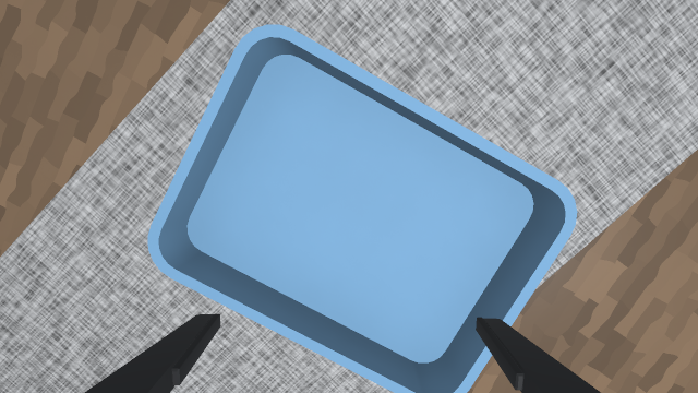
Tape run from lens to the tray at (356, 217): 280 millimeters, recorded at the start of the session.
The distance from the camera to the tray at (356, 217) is 280 millimeters.
